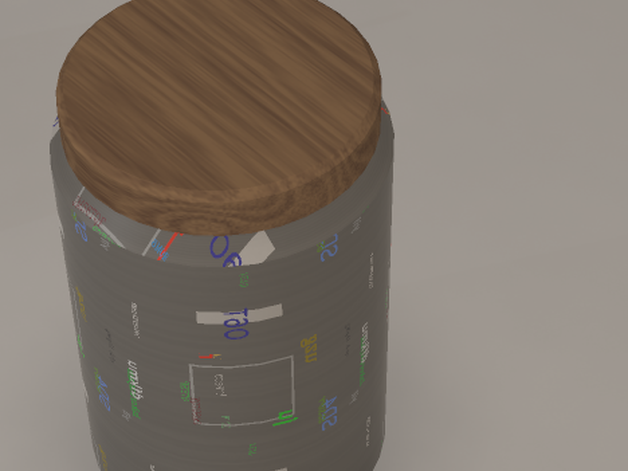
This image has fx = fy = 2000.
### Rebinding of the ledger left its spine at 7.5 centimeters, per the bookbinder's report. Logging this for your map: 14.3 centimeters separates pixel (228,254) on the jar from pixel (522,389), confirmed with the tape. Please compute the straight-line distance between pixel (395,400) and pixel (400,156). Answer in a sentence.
I get 9.3 centimeters.

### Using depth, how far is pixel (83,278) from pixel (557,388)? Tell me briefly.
Straight line: 15.1 centimeters.

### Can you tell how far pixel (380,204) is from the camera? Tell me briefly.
Depth: 44.4 centimeters.

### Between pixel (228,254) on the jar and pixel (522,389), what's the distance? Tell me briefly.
Based on your figure, 14.3 centimeters.

